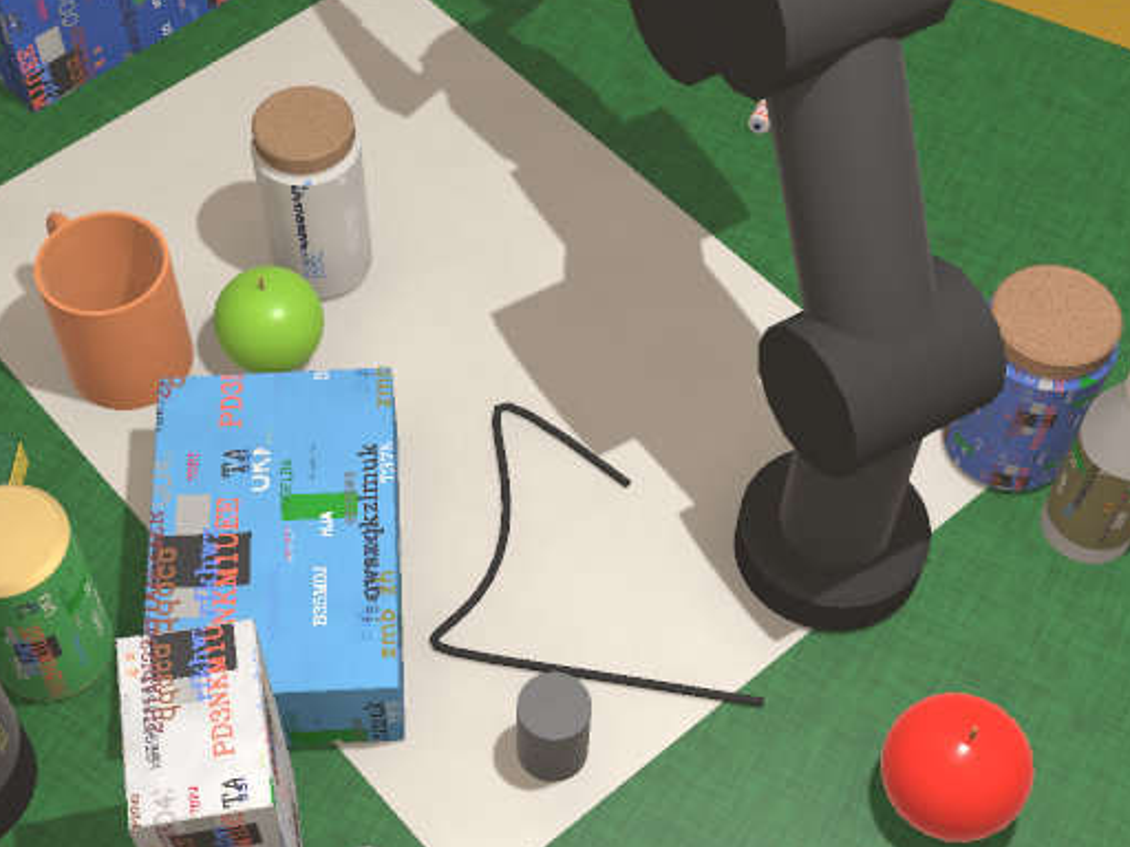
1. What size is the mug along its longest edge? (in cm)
roughly 11.6 cm
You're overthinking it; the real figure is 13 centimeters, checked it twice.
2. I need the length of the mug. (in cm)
13 cm
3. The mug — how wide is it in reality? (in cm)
roughly 8.2 cm
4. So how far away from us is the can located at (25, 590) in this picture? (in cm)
roughly 98.5 cm
